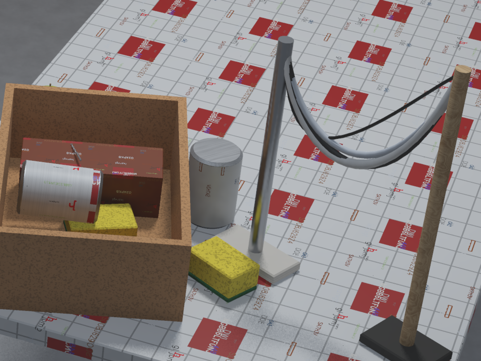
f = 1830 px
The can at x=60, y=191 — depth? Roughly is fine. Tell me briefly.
Estimated at 246 centimetres.
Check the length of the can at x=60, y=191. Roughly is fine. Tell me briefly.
Looks like 11 centimetres.
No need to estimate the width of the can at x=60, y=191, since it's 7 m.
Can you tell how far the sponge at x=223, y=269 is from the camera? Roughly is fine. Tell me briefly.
About 243 centimetres.
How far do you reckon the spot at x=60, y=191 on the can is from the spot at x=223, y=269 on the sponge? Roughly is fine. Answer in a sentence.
It comes to 24 centimetres.
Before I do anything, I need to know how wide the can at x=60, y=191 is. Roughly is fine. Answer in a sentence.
7 m can't be right. It looks like about 7 centimetres.
